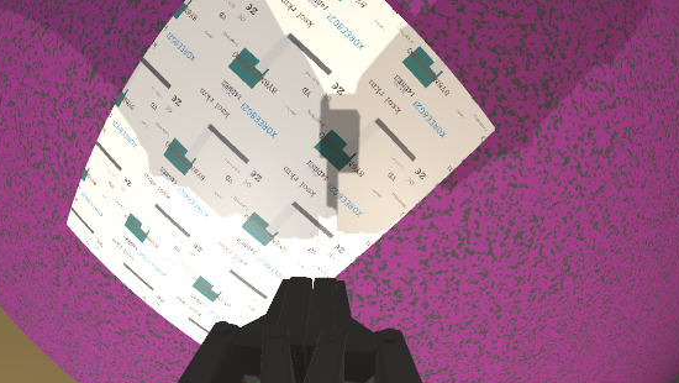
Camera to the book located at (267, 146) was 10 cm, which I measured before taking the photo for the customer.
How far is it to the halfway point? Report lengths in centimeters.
5 cm
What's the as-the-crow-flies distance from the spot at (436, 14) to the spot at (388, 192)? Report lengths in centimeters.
around 6.9 cm
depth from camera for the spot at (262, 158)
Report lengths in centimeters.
around 10.1 cm
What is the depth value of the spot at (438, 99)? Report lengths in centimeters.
around 9.5 cm
